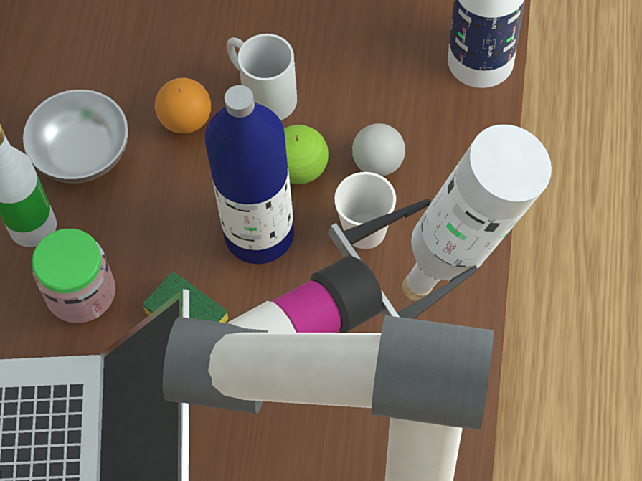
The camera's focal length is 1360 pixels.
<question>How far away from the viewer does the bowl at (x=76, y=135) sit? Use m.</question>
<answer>1.775</answer>
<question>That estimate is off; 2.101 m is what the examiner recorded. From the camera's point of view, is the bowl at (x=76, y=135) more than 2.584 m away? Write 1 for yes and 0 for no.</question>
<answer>0</answer>
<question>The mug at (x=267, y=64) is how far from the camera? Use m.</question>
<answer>2.106</answer>
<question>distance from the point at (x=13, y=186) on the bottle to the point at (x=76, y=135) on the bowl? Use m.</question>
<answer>0.25</answer>
